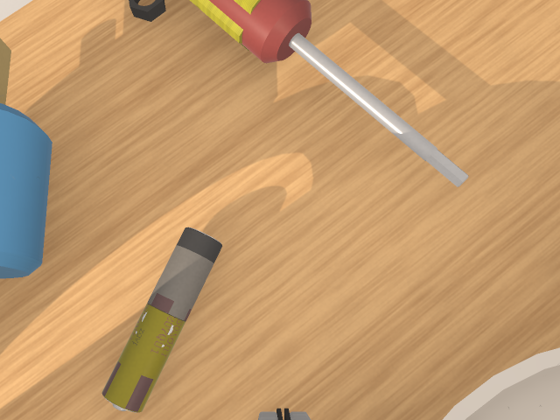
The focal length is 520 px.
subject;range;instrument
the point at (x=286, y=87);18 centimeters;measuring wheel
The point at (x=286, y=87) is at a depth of 18 centimeters.
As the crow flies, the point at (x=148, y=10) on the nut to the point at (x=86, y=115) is 4 centimeters.
